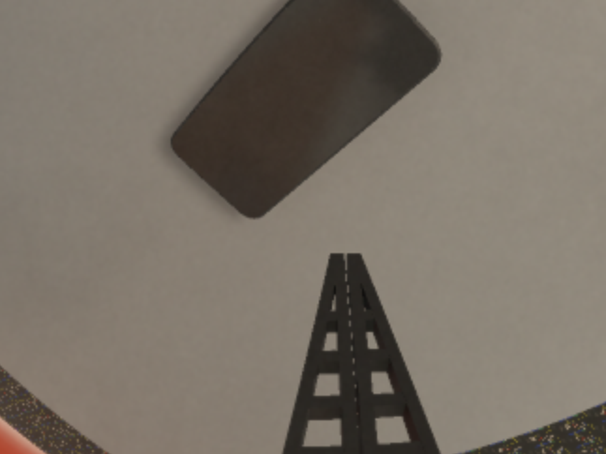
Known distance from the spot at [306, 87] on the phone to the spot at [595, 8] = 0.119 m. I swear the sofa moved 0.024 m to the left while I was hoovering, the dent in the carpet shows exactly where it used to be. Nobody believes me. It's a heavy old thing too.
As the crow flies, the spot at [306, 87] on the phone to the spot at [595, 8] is 0.119 m.
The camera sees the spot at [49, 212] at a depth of 0.249 m.
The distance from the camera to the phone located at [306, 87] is 0.165 m.
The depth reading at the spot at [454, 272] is 0.208 m.
